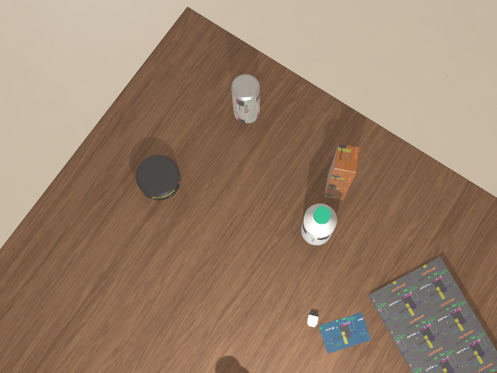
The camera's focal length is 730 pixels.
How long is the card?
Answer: 0.08 meters, roughly.
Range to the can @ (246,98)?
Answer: I'd say 1.35 meters.
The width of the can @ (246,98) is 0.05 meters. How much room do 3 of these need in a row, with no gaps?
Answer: That comes to 0.15 meters.
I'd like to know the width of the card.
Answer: 0.05 meters wide.
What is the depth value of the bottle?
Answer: Depth: 1.28 meters.
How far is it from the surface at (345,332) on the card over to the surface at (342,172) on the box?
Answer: I get 0.31 meters.
